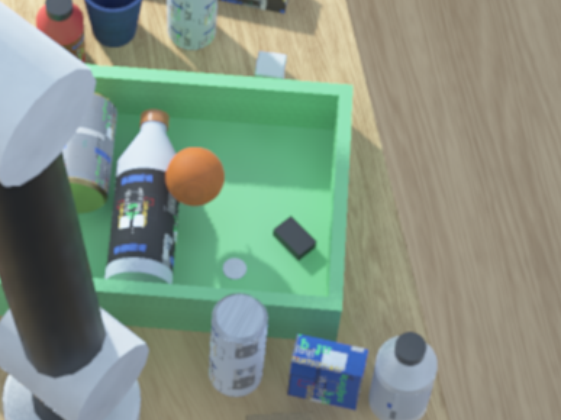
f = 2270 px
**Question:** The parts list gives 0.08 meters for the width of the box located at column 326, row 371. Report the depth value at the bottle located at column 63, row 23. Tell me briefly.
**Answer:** The camera is 2.79 meters from the bottle located at column 63, row 23.

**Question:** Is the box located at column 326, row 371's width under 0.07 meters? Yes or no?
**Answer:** no

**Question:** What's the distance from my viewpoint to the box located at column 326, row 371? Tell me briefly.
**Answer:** The depth is 2.57 meters.

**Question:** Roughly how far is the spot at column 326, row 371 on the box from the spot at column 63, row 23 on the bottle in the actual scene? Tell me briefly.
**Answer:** Straight line: 0.55 meters.

